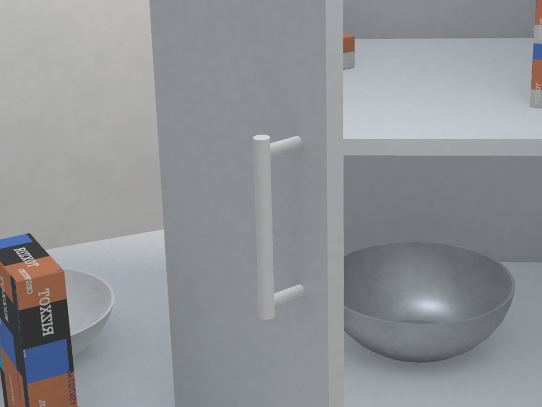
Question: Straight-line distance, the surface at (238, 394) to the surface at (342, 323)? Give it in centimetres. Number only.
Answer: 15

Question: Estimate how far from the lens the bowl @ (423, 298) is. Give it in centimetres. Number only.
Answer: 119.3

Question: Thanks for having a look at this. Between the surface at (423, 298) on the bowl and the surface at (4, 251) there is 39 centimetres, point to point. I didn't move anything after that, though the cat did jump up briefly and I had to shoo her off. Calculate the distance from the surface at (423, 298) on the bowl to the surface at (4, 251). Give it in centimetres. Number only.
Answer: 39

